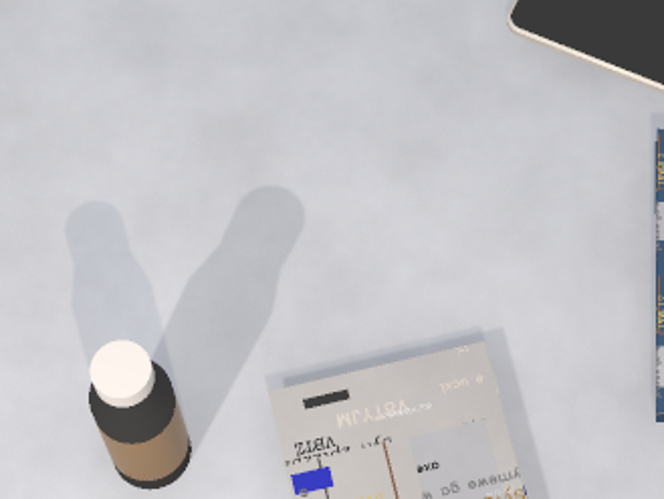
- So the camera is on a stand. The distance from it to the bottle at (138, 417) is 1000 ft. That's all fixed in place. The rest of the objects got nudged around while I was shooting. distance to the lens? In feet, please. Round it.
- About 4 ft, going by the photo. Is 1000 ft a typo?
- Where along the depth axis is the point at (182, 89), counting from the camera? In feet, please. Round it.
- Close to 5 ft.
